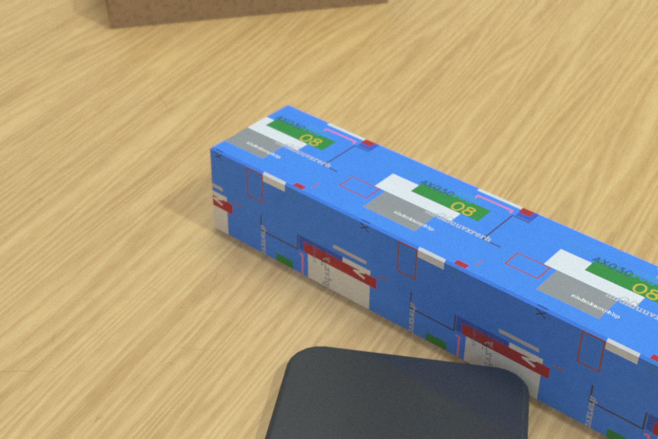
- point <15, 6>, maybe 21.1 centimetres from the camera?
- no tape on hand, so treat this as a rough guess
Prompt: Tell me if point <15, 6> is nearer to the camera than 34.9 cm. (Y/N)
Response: N.

